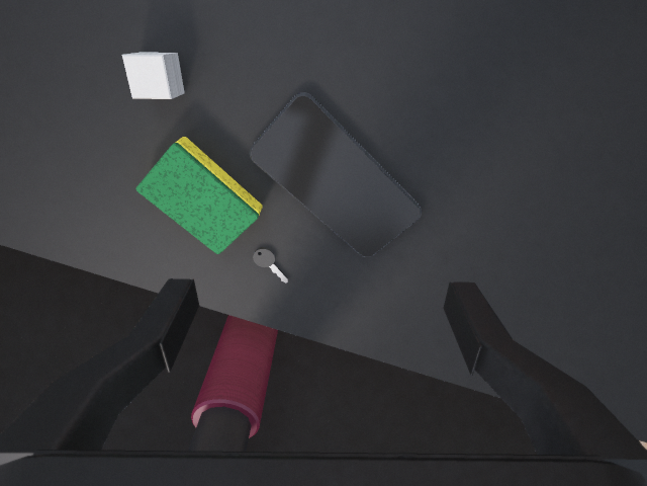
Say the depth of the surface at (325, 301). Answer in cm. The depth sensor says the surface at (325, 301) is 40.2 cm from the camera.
40.2
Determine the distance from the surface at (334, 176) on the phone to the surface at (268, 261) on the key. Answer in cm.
11.3
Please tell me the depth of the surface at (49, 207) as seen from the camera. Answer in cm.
35.4
